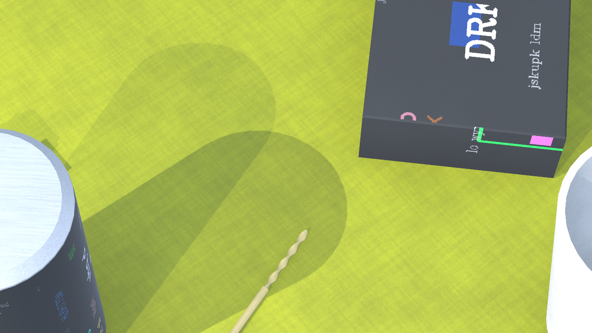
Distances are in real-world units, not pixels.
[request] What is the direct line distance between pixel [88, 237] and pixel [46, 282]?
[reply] 128 millimetres
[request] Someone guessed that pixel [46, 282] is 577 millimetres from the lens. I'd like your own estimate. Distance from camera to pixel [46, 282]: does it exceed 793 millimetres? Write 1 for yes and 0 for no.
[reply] 0
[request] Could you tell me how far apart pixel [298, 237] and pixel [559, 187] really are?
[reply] 120 millimetres
